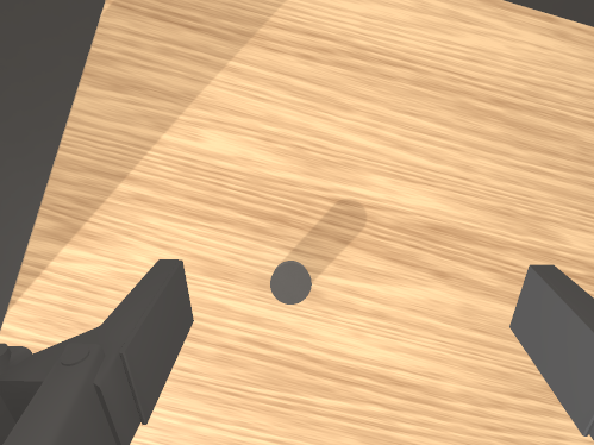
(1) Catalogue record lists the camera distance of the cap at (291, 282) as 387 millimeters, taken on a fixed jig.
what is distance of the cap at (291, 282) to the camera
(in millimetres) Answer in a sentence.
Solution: The depth of the cap at (291, 282) is 387 mm.
